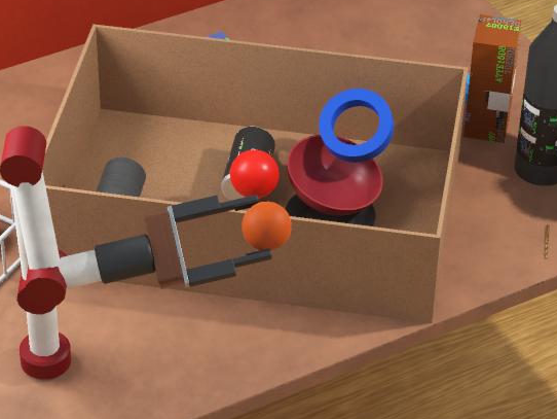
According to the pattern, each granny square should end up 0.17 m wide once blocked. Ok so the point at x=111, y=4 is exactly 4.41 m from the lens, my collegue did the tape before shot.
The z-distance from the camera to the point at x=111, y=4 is 4.41 m.
